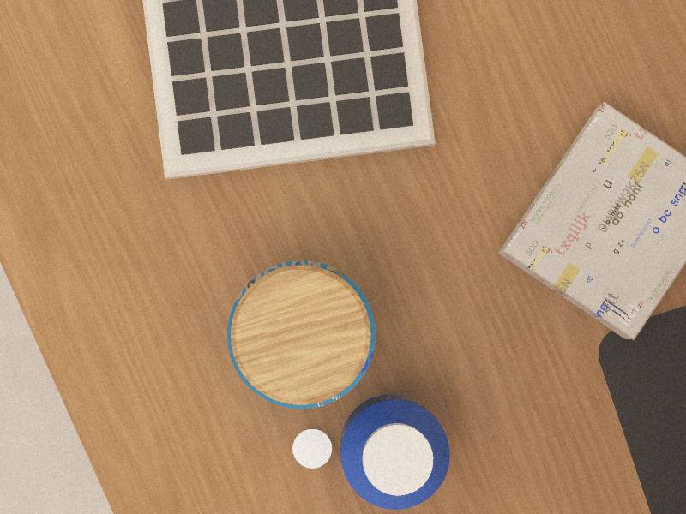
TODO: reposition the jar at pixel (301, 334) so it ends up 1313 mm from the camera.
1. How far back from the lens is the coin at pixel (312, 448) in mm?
It's about 849 mm away.
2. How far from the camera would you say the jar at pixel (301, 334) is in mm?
I'd say 723 mm.
